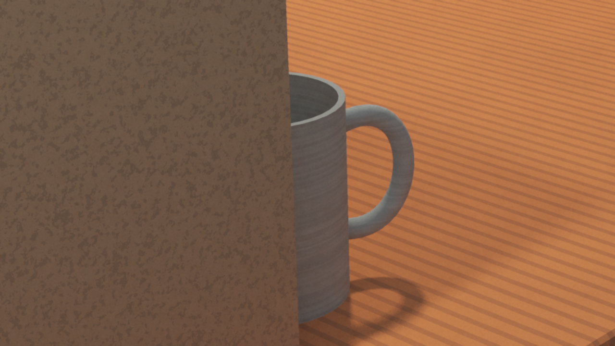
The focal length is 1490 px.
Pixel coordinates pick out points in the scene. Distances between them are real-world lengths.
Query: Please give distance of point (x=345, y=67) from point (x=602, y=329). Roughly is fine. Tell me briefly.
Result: Around 39 cm.
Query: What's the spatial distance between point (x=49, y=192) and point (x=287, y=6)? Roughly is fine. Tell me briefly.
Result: My estimate is 64 cm.
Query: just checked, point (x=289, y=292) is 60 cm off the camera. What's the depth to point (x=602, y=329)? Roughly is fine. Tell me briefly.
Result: It's 65 cm away.
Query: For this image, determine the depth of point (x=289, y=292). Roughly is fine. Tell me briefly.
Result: It's 60 cm away.
